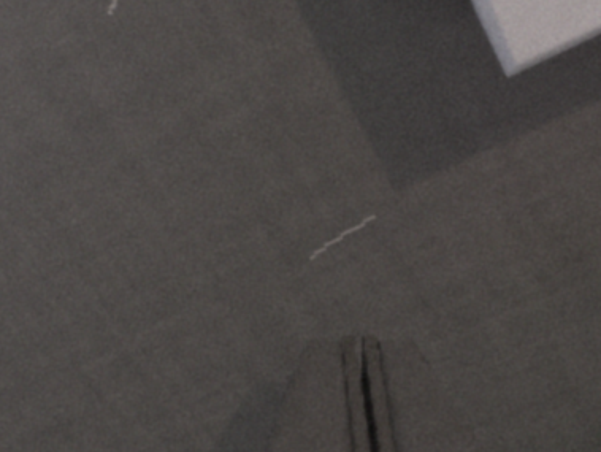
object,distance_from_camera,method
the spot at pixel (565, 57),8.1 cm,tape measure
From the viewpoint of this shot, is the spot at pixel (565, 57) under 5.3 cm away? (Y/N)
N
